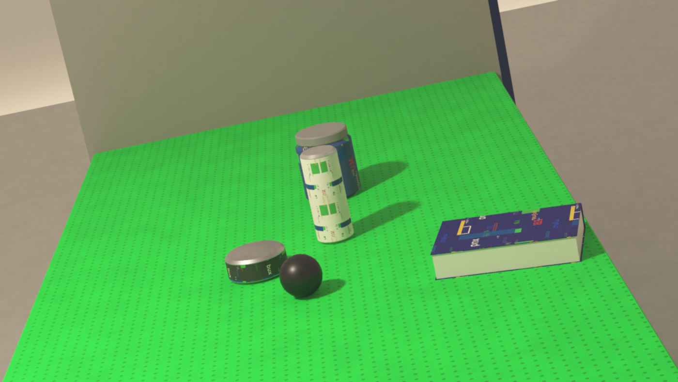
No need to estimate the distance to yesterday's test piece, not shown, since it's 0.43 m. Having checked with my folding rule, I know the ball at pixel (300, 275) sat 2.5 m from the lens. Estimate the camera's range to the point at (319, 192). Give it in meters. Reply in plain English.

2.73 m from the camera.

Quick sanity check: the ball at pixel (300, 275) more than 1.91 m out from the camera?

Yes

